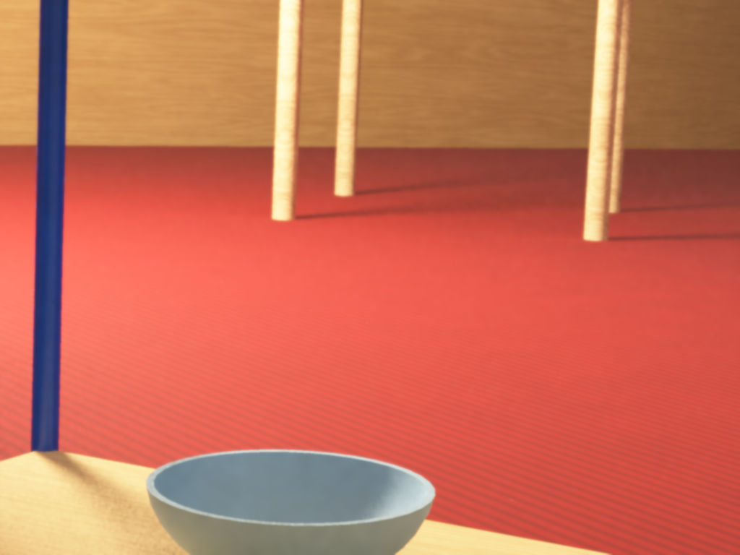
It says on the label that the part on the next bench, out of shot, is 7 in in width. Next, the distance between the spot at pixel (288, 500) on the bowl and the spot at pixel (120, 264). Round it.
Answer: My estimate is 37 in.
